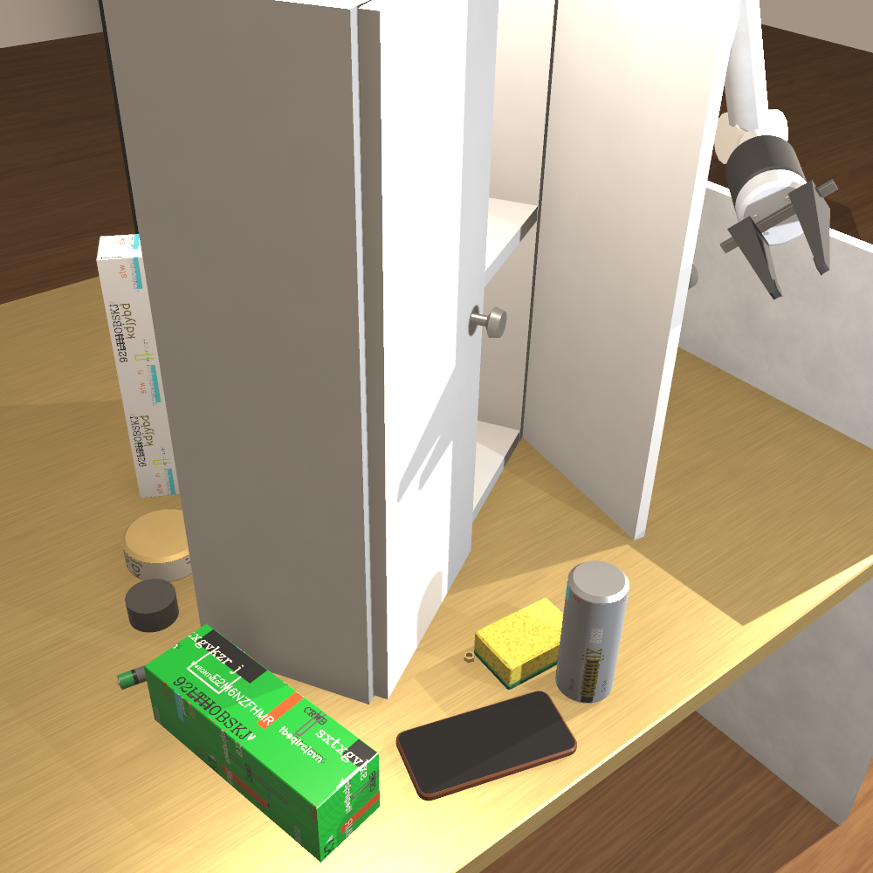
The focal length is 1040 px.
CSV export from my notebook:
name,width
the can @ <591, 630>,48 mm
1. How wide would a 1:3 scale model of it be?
16 mm
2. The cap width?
43 mm
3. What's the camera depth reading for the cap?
935 mm
